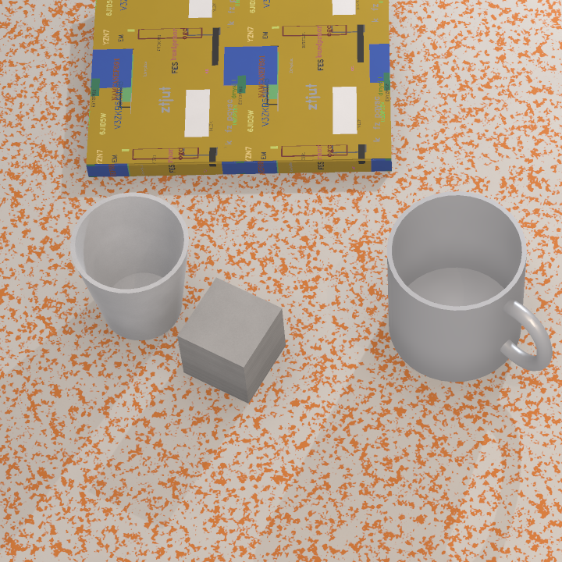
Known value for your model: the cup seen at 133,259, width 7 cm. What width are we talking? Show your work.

Physical size = 7.0 cm (as stated)
So the width is 7.0 cm.
